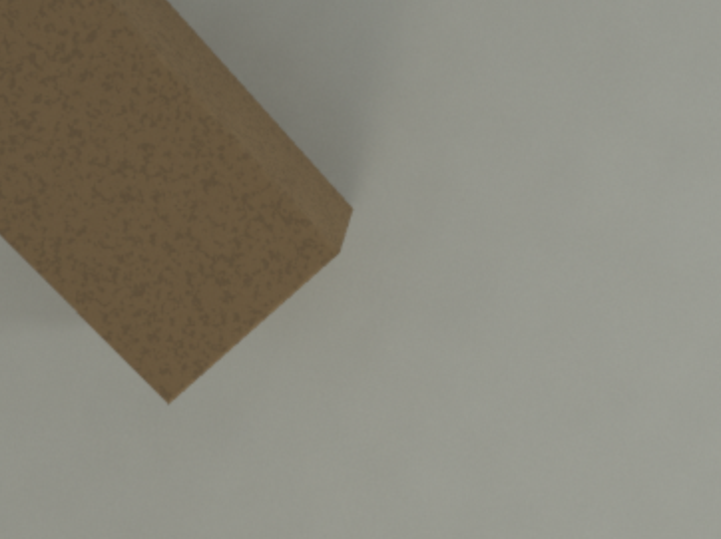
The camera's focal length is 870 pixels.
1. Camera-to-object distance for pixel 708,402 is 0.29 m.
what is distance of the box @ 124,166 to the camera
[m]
about 0.195 metres
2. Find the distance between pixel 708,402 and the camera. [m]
0.29 metres
